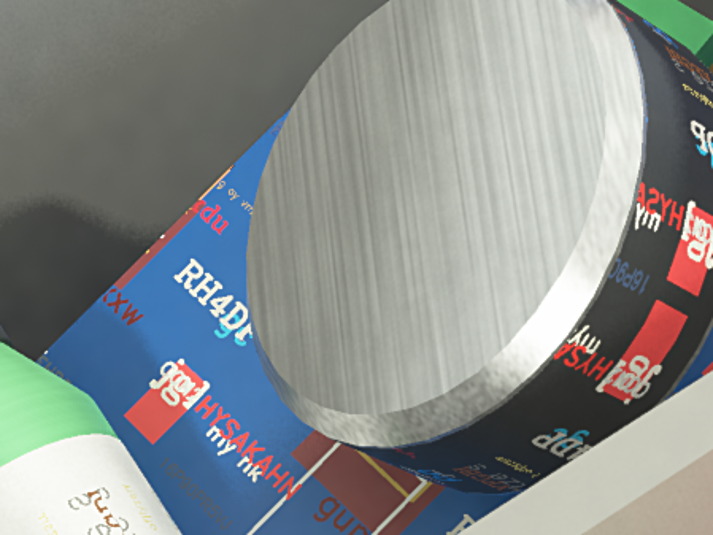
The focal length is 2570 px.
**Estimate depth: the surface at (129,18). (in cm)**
49.5

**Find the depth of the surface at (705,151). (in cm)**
40

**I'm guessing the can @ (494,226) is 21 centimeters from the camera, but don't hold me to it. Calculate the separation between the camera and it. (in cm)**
39.8

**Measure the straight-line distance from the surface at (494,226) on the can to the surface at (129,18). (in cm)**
12.4

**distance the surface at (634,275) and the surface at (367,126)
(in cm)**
6.1

